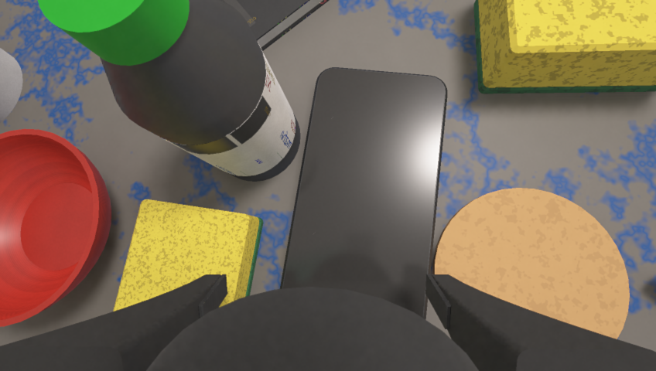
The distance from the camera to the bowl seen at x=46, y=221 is 0.181 metres.
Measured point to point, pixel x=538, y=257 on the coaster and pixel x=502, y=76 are 0.091 metres apart.
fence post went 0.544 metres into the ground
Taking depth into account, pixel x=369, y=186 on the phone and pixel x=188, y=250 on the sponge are 0.095 metres apart.
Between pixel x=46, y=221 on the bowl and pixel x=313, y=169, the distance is 0.161 metres.
